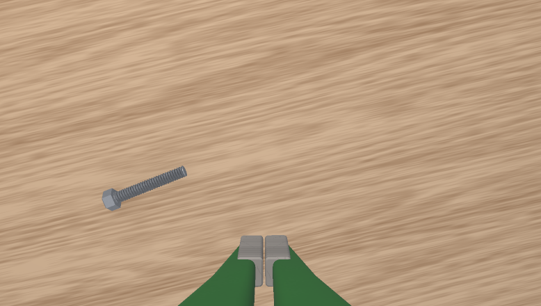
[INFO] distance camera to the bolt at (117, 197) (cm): 16.9
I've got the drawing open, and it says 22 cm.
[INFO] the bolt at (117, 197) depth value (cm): 22
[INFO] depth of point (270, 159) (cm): 22.9
